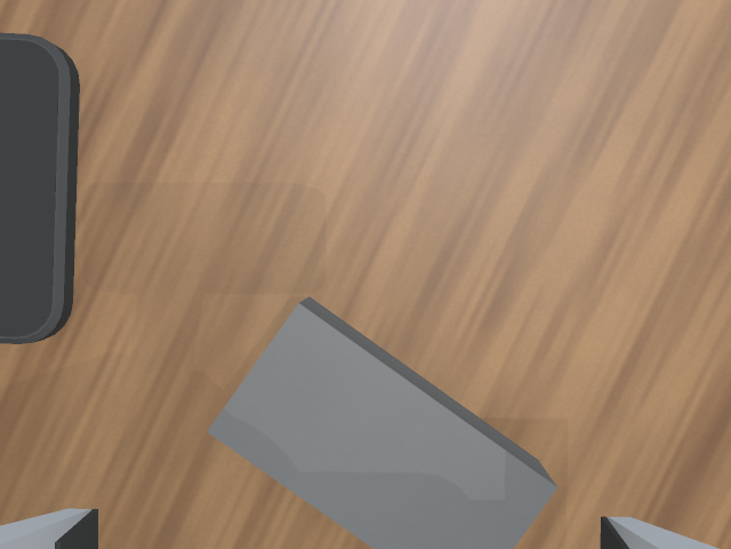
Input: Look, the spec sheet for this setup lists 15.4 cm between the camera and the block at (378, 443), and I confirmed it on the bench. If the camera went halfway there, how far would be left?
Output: That would be 7.7 cm.
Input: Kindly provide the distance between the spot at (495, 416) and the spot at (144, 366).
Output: I get 9 cm.
